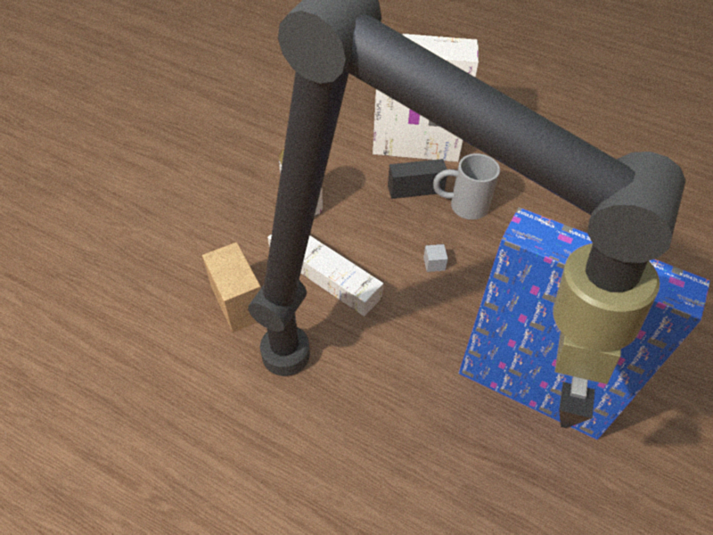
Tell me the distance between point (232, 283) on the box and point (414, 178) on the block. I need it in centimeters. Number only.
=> 37.6
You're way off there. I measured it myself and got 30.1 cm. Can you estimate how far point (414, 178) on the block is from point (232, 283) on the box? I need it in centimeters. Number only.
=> 30.1
